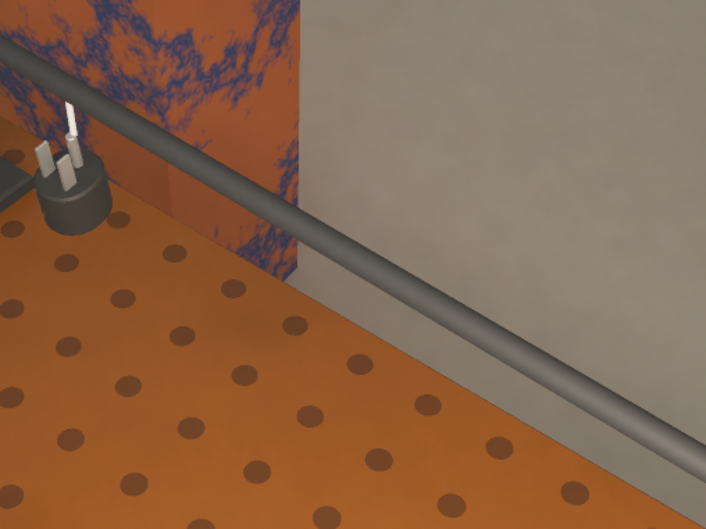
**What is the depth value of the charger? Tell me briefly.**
The camera sees the charger at a depth of 564 millimetres.

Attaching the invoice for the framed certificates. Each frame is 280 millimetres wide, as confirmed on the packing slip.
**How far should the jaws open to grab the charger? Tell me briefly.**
Edge to edge, the charger spans 30 millimetres.

